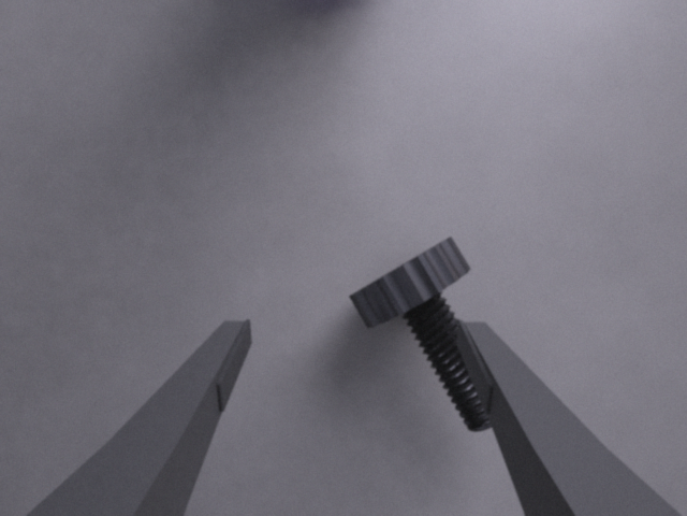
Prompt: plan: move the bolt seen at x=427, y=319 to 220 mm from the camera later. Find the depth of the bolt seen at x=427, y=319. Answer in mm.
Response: approx. 183 mm

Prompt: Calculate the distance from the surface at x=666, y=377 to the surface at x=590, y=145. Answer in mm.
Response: approx. 112 mm

